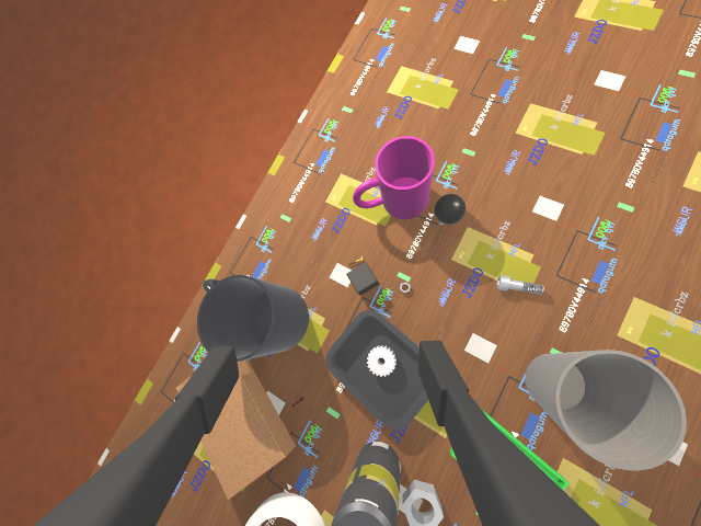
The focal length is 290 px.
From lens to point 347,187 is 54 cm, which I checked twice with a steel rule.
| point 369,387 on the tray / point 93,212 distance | 195 cm. |
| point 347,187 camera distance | 54 cm. |
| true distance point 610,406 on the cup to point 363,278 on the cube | 35 cm. |
